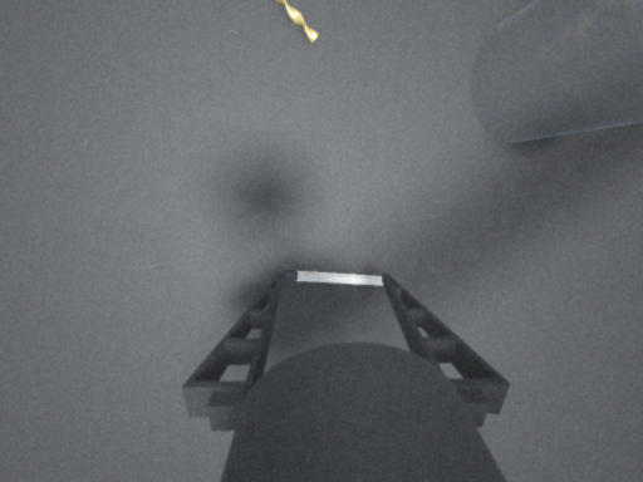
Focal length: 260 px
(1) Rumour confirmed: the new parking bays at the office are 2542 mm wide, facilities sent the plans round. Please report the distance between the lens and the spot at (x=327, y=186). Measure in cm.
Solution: 17.9 centimetres.
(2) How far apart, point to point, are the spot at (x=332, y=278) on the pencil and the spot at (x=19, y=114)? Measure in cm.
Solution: 19.3 centimetres.
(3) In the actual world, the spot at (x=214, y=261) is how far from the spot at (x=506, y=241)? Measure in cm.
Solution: 23.4 centimetres.
